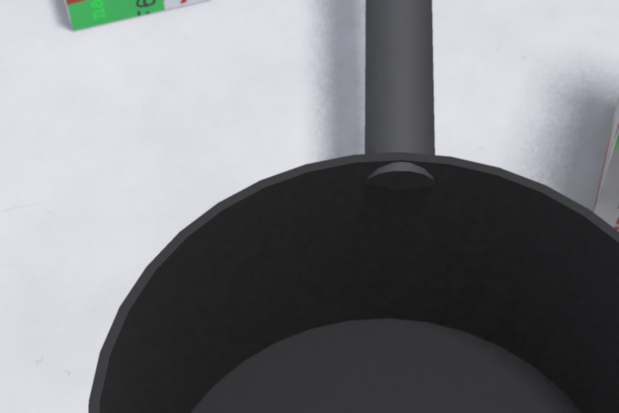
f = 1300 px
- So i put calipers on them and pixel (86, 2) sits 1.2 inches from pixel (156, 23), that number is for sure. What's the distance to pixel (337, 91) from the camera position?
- 20.2 inches
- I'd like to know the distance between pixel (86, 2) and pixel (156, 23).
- 1.2 inches
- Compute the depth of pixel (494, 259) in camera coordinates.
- 16.1 inches
